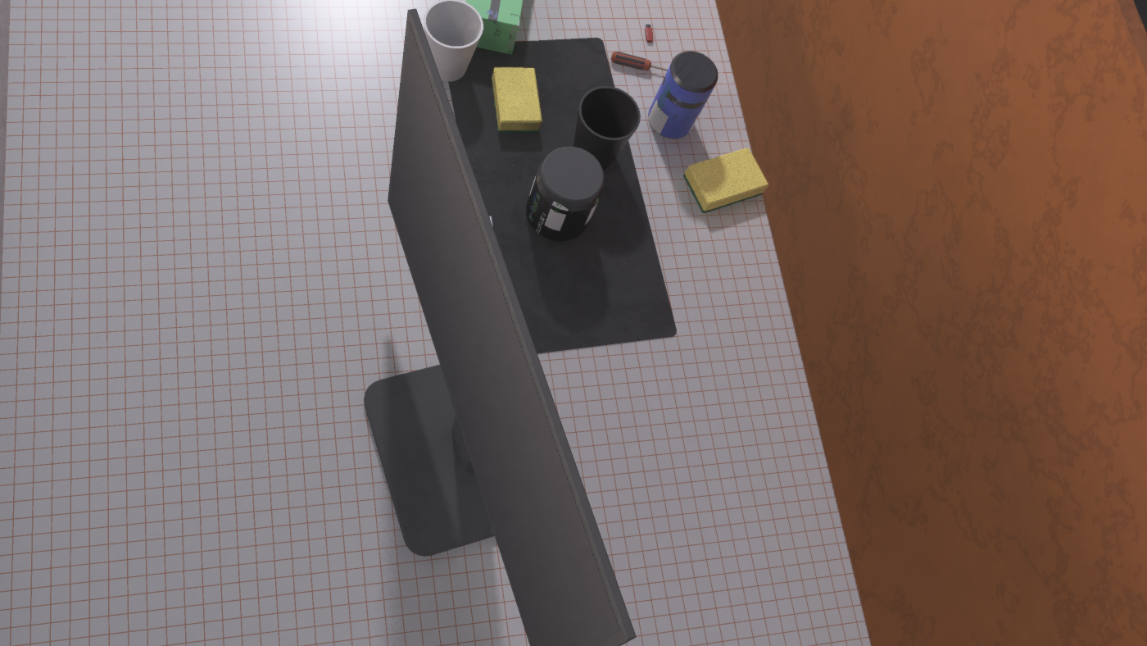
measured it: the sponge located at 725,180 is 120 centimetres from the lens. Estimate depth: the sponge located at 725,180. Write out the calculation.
Distance = 120.0 cm (from the question)
So the depth is 120.0 cm.
